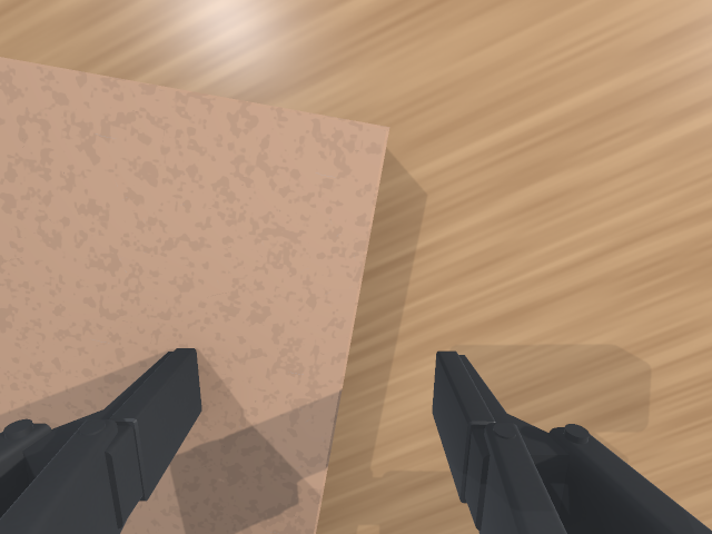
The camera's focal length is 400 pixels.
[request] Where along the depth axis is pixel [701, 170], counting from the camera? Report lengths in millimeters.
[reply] 152
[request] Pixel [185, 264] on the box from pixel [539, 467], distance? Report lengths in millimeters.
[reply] 102
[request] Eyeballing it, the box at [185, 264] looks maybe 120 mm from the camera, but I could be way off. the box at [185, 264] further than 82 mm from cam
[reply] yep
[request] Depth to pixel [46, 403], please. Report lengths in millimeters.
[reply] 126
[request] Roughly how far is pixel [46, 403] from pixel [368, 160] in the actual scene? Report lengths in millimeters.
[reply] 126
